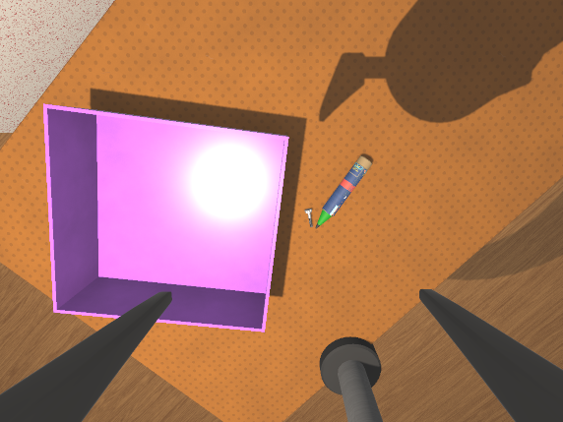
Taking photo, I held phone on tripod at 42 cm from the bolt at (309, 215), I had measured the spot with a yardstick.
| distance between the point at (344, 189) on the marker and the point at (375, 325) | 22 cm |
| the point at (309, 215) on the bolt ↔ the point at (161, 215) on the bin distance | 19 cm |
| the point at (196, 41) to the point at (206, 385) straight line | 48 cm |
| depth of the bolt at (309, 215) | 42 cm |
